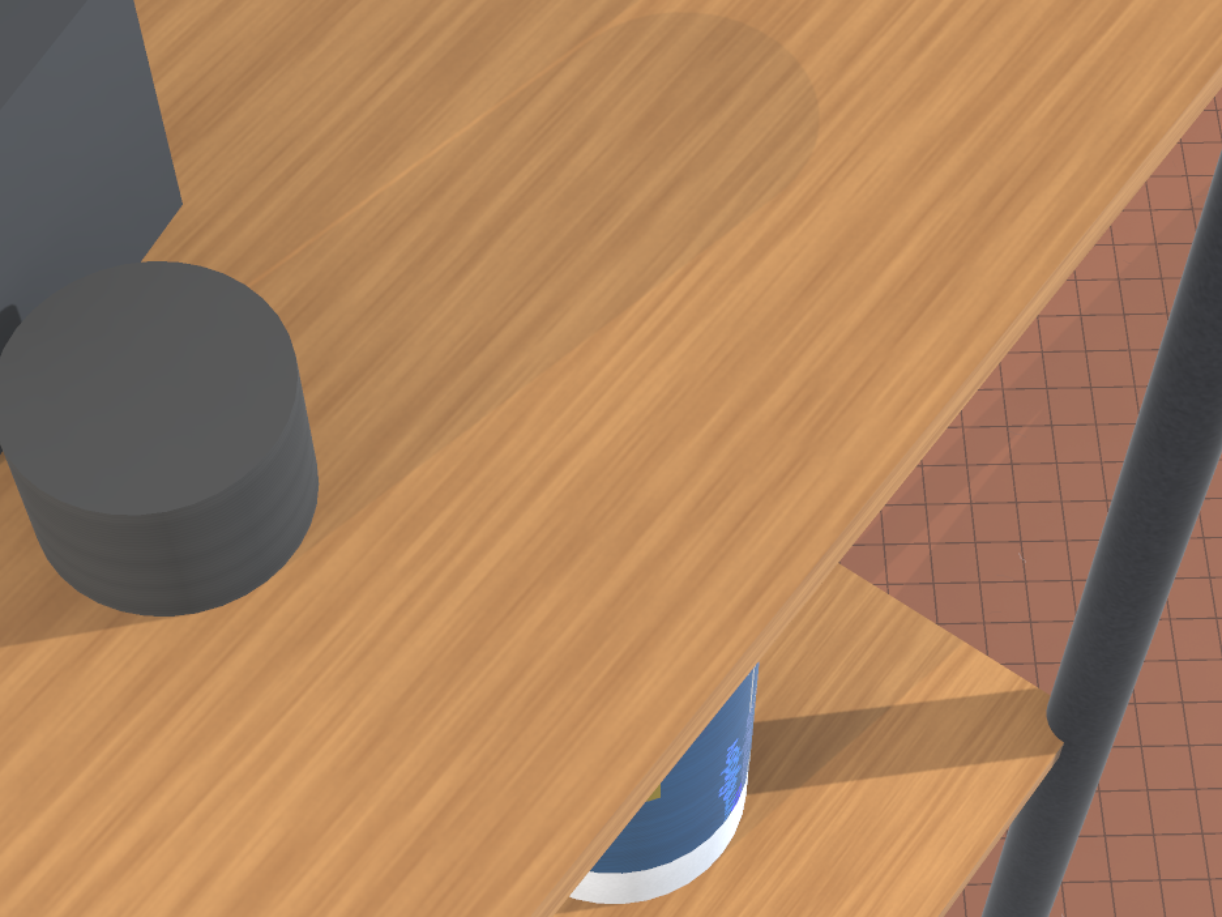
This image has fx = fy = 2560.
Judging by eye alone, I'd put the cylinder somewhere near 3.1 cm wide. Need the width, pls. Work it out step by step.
Depth ≈ 24.9 cm
Edge pixels: (13, 477), (303, 401)
Apparent size = sqrt((303 - 13)^2 + (477 - 401)^2) = 300 px
Physical size = depth * apparent size / focal length = 24.9 * 300 / 2560 = 2.9 cm
